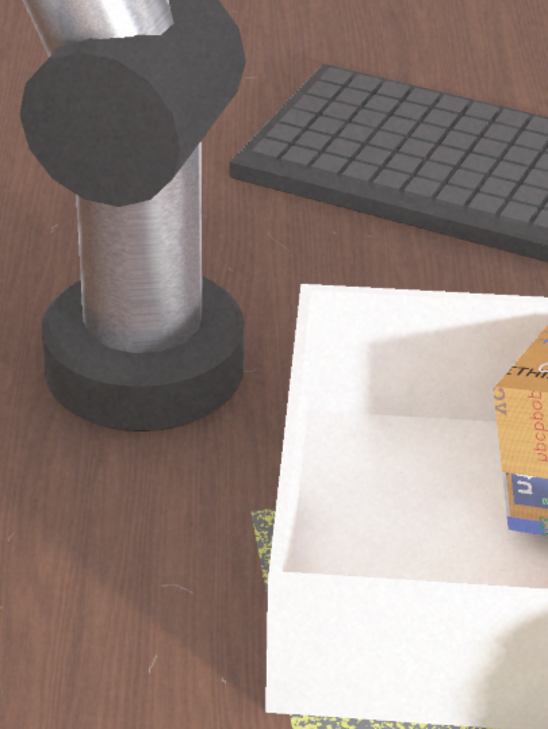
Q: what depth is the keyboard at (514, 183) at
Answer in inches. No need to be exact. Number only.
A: 43
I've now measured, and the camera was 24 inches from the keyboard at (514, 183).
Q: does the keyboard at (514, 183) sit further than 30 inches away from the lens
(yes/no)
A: No.
